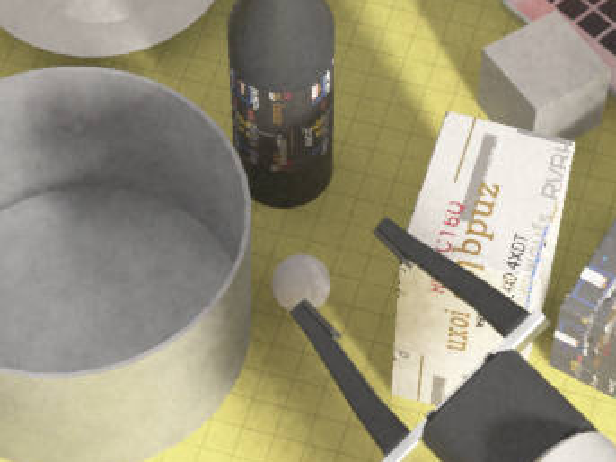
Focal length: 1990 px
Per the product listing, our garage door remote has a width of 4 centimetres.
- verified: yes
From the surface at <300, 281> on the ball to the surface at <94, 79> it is 16 centimetres.
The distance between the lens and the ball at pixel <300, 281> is 114 centimetres.
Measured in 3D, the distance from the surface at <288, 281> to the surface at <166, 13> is 23 centimetres.
